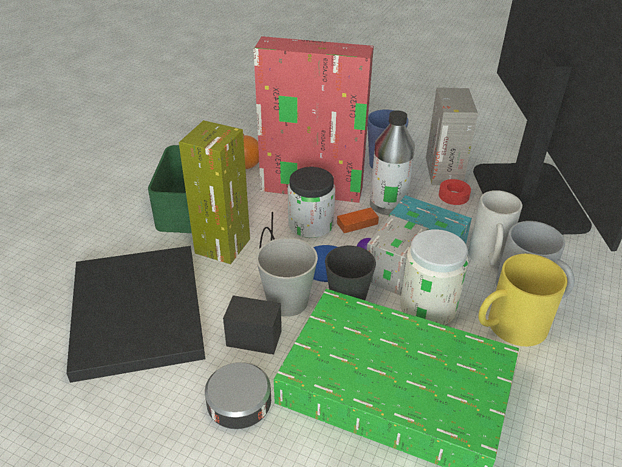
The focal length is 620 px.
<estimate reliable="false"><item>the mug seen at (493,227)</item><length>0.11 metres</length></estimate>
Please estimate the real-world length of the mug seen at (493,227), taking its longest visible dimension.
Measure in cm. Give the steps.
Distance from the camera ≈ 101.5 cm
Endpoints: (485, 266), (504, 191)
Size in the image = √((504 - 485)² + (266 - 191)²) = 77 px
Real size = distance from the camera · size in the image / focal length = 101.5 · 77 / 620 = 12.6 cm
